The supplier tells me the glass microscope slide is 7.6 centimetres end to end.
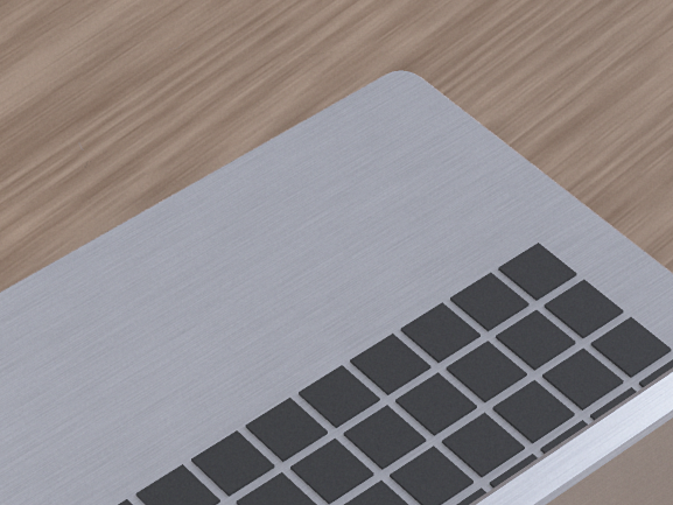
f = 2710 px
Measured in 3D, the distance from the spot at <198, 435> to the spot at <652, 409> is 25 centimetres.
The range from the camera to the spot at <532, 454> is 74 centimetres.
